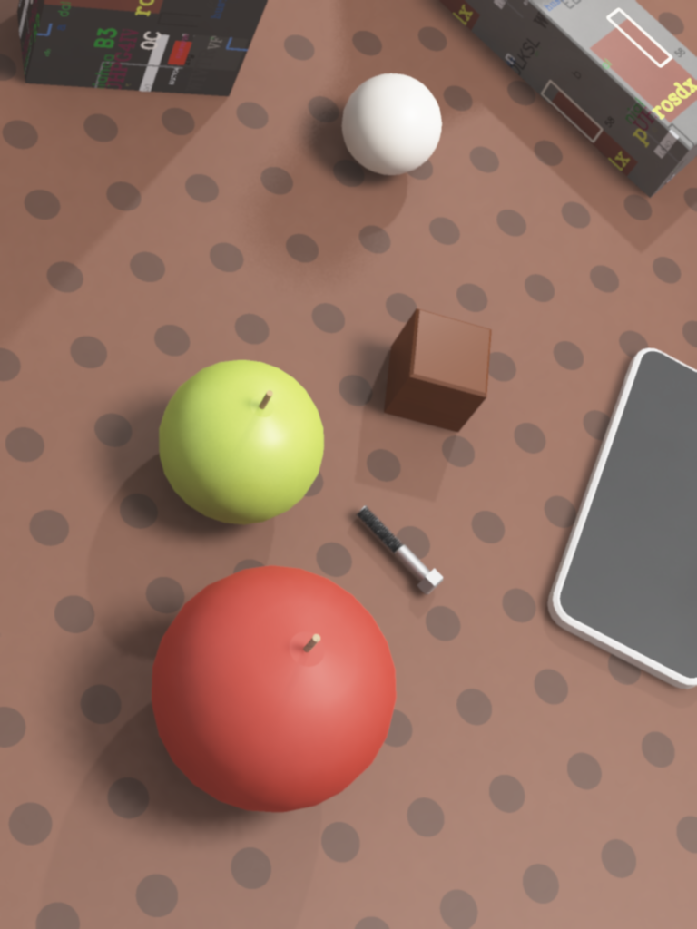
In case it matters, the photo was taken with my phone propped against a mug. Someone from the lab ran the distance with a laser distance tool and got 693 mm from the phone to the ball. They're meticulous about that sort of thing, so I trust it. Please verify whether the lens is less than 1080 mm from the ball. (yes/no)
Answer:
Yes
